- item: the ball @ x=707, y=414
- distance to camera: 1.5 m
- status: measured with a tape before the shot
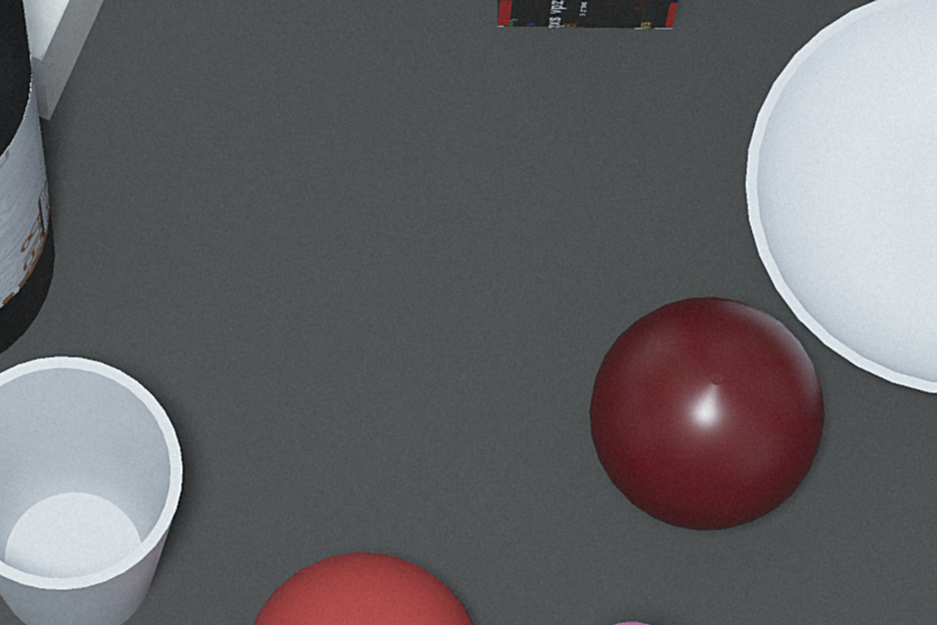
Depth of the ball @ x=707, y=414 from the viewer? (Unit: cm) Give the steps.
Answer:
Depth = 150.0 cm, as given
No estimate is needed, so the answer is 150.0 cm.
